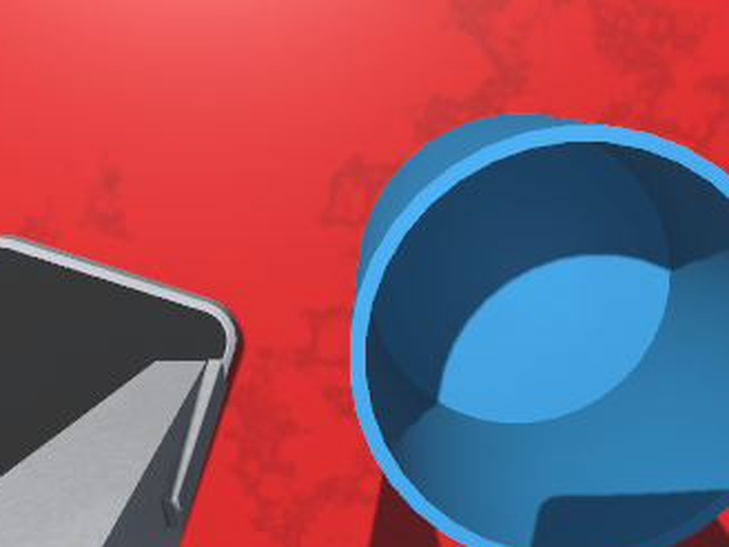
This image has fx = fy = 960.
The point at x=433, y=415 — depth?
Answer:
Roughly 244 mm.
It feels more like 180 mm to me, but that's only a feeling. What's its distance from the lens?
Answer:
That's 244 mm.
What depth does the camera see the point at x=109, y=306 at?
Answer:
Estimated at 251 mm.
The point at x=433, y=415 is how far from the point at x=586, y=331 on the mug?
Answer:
Straight line: 48 mm.
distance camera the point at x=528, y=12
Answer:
Close to 243 mm.
